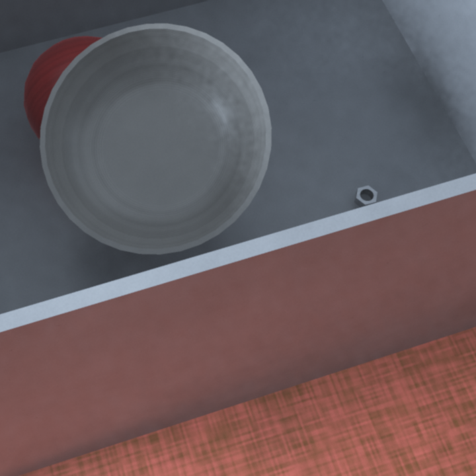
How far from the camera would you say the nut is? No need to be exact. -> About 49 centimetres.
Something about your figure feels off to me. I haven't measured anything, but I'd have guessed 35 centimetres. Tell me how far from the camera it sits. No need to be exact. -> 49 centimetres from the camera.
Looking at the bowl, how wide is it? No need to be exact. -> Just about 13 centimetres.
